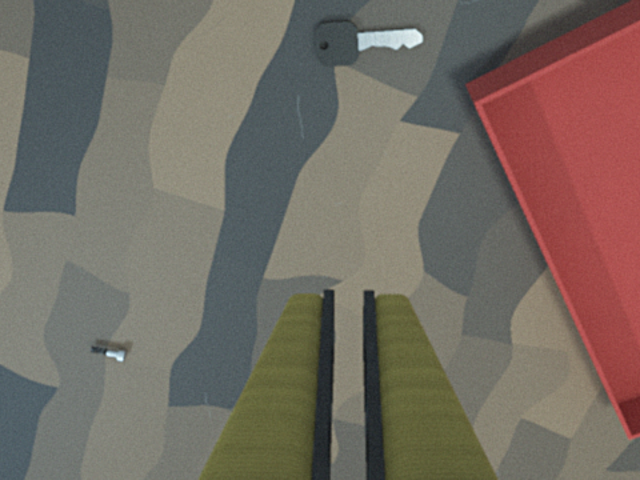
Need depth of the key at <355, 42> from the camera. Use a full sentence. The range from the camera to the key at <355, 42> is 11.5 inches.
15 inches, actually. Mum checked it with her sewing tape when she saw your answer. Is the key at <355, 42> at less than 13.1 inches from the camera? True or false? false
